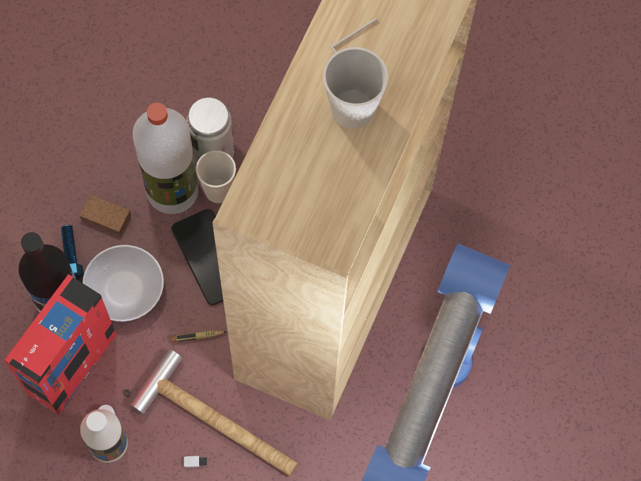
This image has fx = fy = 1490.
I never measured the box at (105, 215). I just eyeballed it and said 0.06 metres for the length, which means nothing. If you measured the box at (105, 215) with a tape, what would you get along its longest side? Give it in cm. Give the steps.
Depth ≈ 247.3 cm
Edge pixels: (84, 206), (126, 223)
Size in pixels = √((126 − 84)² + (223 − 206)²) = 45 px
Real size = depth × size in pixels ÷ focal length = 247.3 × 45 ÷ 1490 = 7.5 cm
